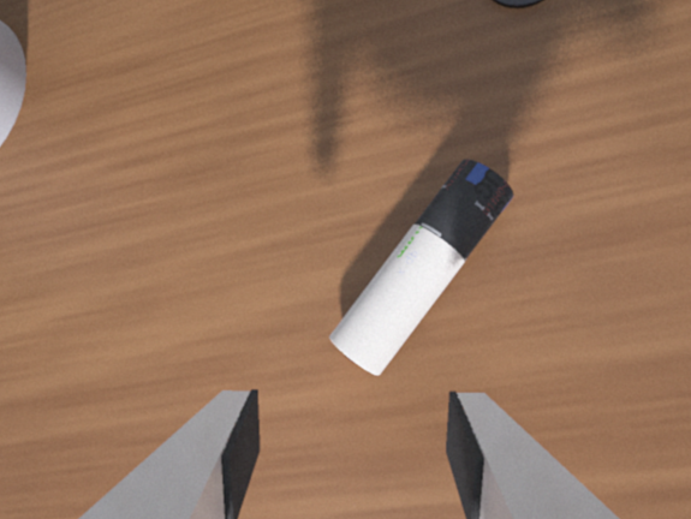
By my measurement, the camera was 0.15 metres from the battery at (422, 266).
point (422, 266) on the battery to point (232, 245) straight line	0.081 metres
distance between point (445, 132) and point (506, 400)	0.098 metres
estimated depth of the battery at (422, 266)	0.15 metres
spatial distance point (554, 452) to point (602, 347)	0.037 metres
